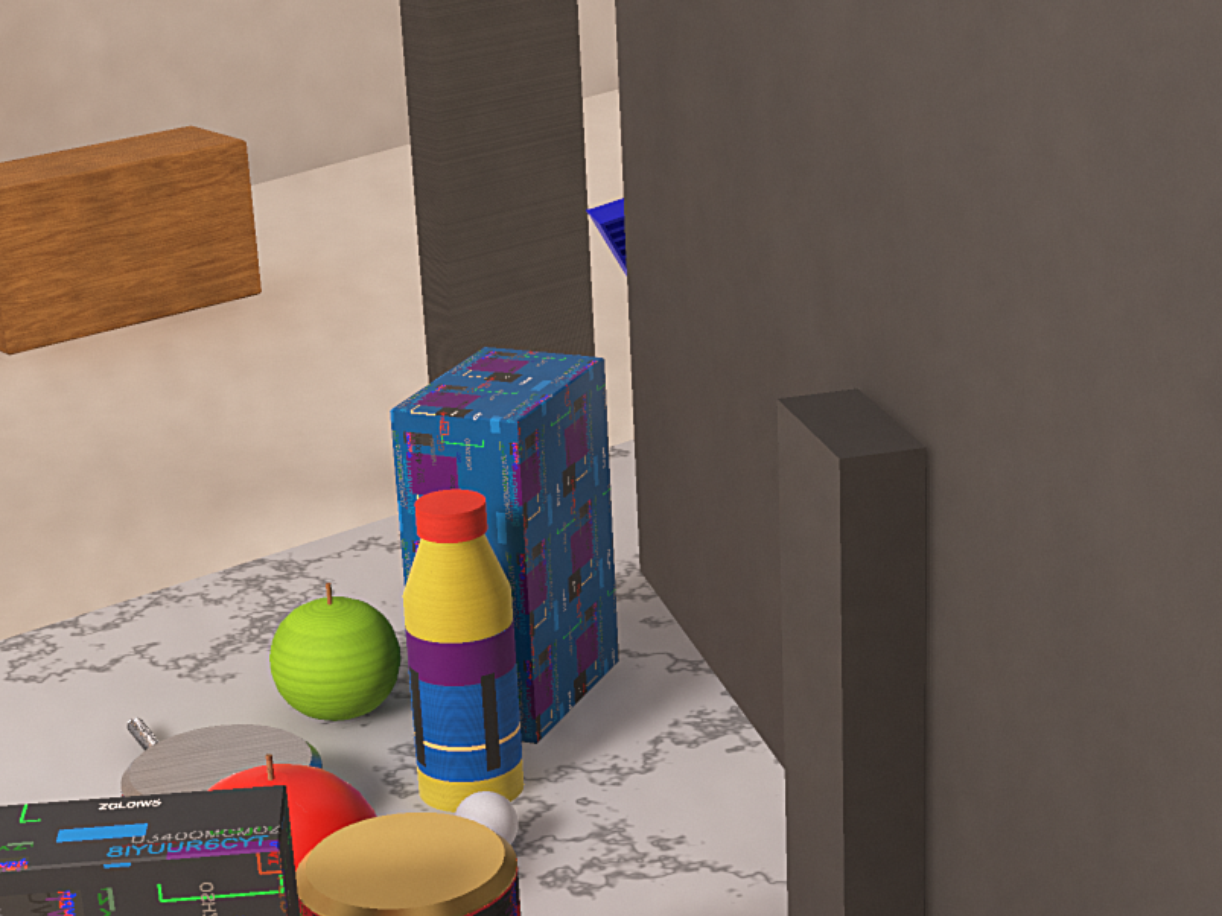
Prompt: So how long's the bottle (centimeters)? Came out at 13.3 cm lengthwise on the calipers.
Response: 13.3 cm

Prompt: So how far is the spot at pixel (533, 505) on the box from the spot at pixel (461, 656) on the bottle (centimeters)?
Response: 8.9 cm

